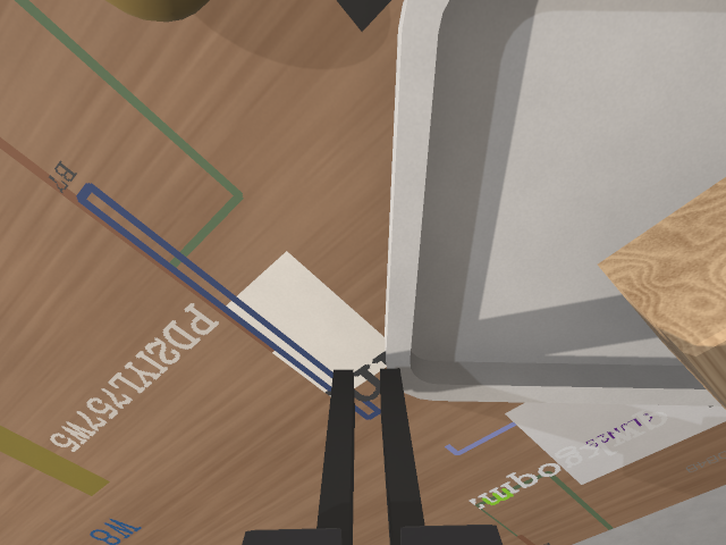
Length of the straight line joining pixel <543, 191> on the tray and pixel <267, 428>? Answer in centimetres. roughly 13 cm
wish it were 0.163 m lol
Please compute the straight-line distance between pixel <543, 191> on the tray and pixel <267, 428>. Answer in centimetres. I get 13 cm.
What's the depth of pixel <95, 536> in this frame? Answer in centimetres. The depth is 20.4 cm.
